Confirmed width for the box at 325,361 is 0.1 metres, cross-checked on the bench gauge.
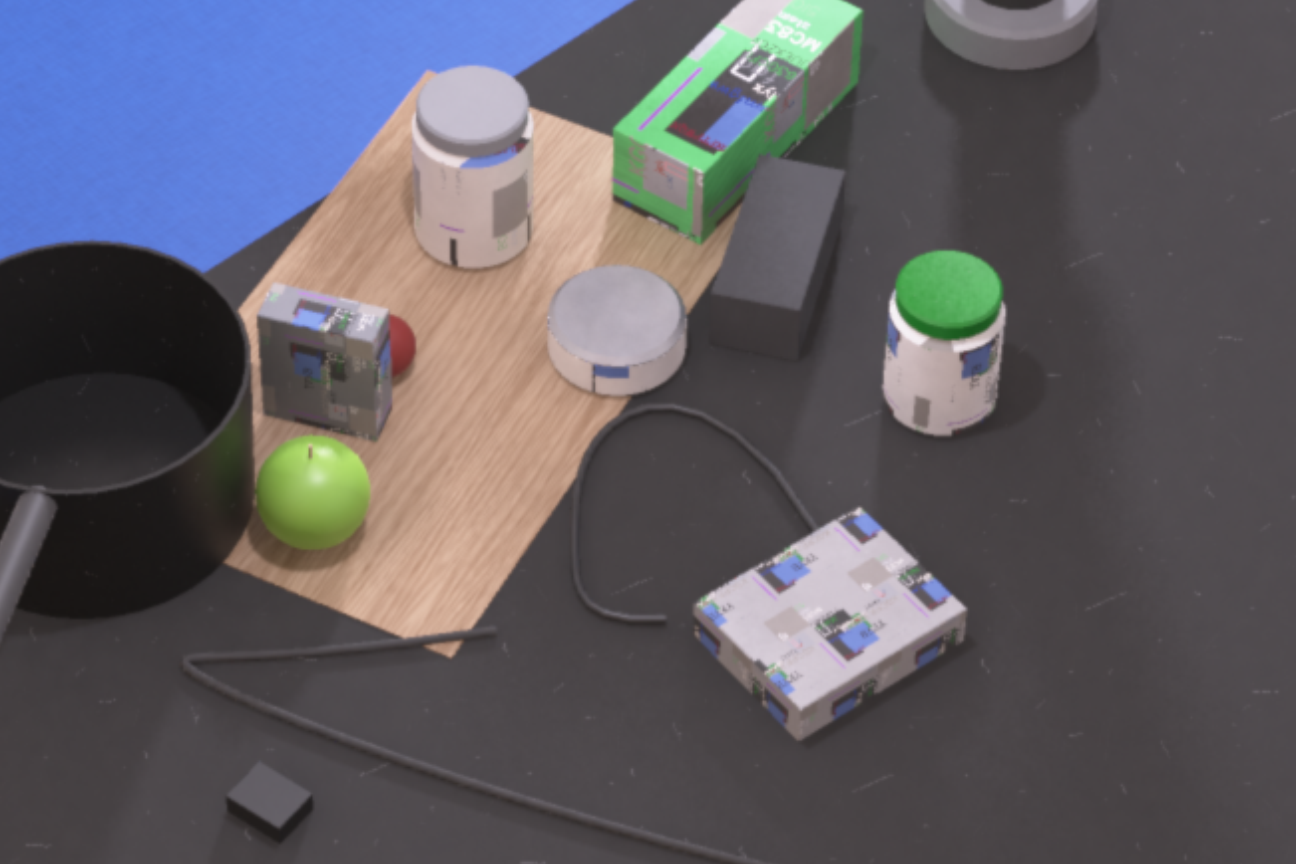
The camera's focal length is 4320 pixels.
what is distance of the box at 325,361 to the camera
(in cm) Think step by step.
Real size ≈ 10.0 cm (given)
Opposite edges: (260, 346), (392, 377)
Apparent size = √((392 - 260)² + (377 - 346)²) = 136 px
Depth = focal length · real size / apparent size = 4320 · 10.0 / 136 = 317.6 cm
